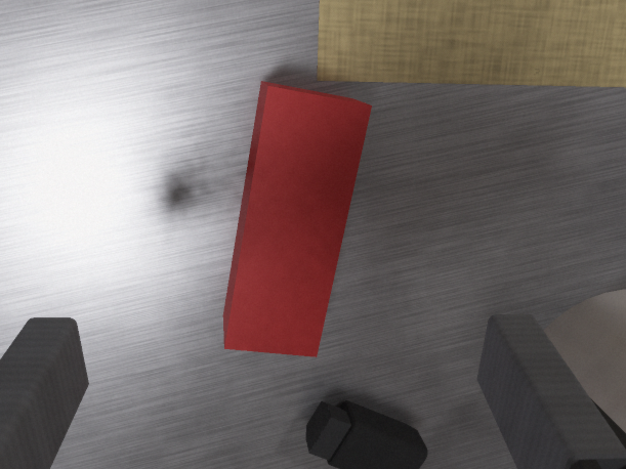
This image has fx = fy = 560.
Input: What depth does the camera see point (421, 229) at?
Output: Roughly 0.206 meters.
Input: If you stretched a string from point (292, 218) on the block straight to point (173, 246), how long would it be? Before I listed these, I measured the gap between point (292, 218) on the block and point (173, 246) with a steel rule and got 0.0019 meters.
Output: It looks closer to 0.048 meters, so I'd double-check that 0.0019 meters.
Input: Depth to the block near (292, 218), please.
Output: Roughly 0.171 meters.
